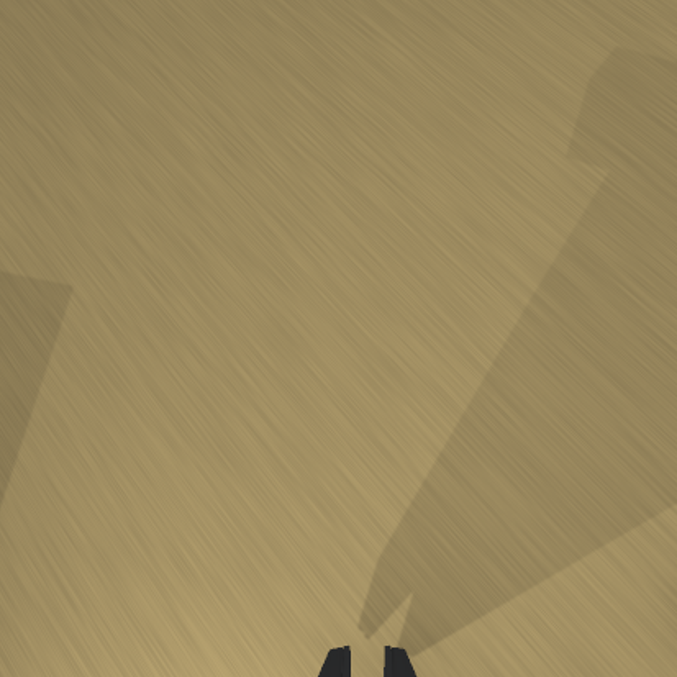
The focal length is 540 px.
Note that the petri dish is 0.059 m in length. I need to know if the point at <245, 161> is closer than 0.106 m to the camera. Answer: No.
